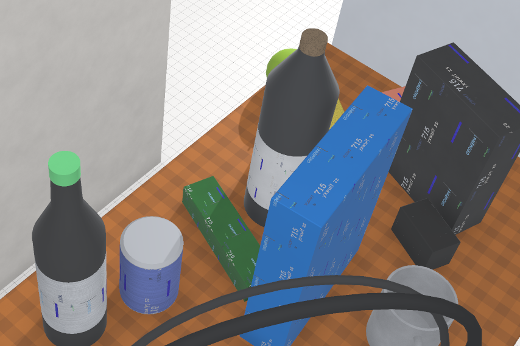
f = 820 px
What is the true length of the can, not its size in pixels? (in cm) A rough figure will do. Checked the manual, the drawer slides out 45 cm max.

Looks like 12 cm.

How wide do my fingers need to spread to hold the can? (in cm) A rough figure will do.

roughly 7 cm

